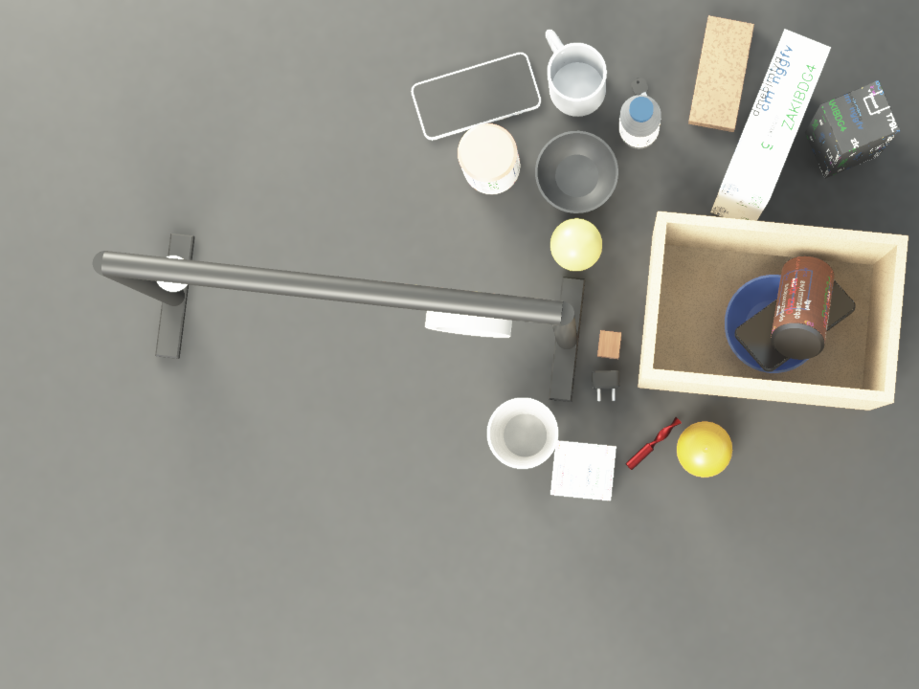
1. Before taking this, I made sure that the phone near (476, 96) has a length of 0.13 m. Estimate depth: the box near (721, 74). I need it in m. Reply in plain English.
The distance between the lens and the box near (721, 74) is 2.21 m.
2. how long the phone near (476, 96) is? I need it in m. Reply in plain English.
The longest visible dimension of the phone near (476, 96) is 0.13 m.
